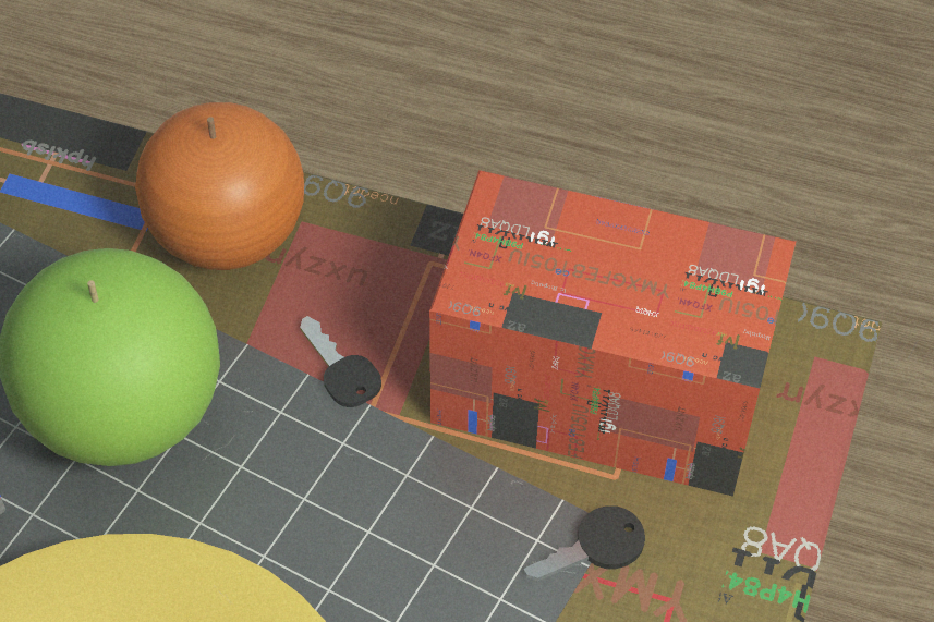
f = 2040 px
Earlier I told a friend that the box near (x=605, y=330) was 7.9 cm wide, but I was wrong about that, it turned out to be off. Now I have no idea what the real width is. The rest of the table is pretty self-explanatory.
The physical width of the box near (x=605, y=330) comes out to 12 cm.
